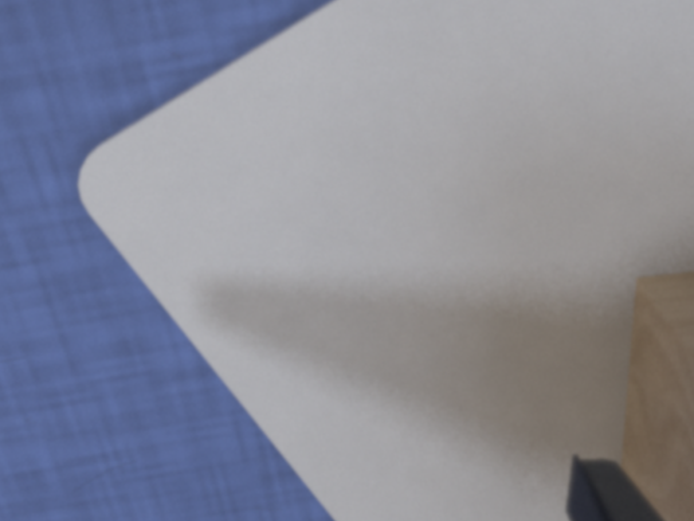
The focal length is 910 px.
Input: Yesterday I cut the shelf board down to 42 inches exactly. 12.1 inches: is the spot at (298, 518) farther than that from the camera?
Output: No
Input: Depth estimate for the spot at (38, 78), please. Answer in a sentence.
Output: Seen from the camera, the spot at (38, 78) lies at a depth of 6.2 inches.
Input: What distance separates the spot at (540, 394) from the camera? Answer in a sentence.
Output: The camera is separated from the spot at (540, 394) by 7.7 inches.
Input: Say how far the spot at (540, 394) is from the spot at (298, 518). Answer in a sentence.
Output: A string stretched from the spot at (540, 394) to the spot at (298, 518) would measure 2.5 inches.
